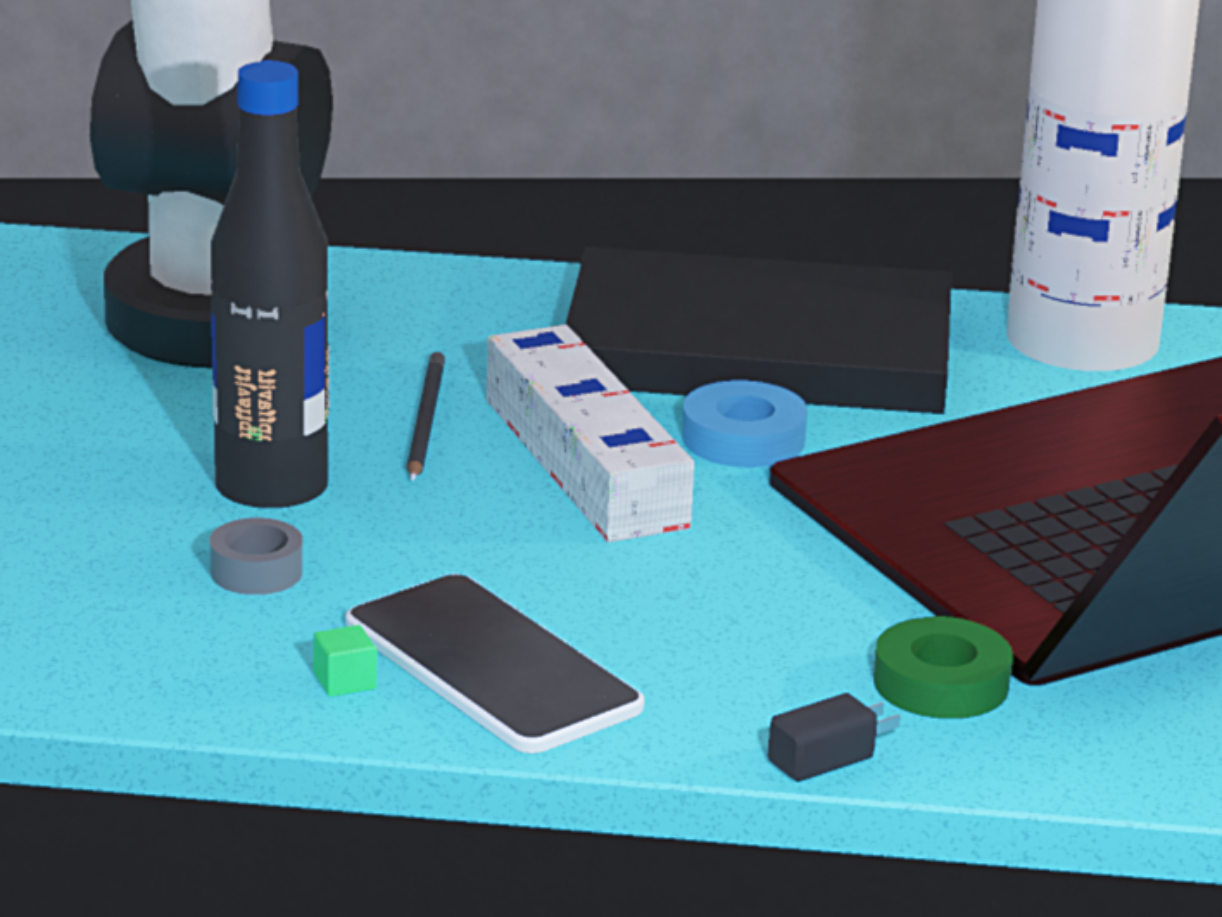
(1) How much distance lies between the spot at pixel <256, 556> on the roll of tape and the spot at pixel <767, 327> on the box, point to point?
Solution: about 0.38 m
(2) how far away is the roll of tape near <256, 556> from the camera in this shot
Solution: about 1.82 m
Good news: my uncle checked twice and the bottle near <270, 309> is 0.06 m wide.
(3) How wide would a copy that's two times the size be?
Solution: 0.12 m
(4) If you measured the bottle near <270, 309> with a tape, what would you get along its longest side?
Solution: about 0.24 m
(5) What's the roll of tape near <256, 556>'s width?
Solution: about 0.05 m
